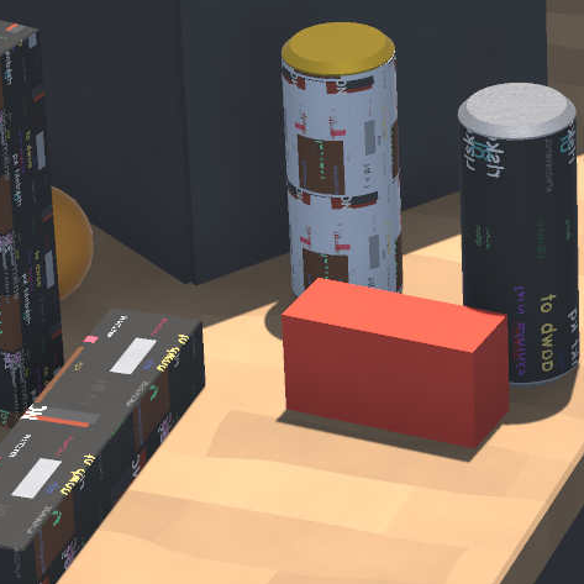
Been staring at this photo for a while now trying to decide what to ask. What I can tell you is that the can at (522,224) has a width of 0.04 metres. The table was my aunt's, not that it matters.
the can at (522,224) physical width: 0.04 metres.
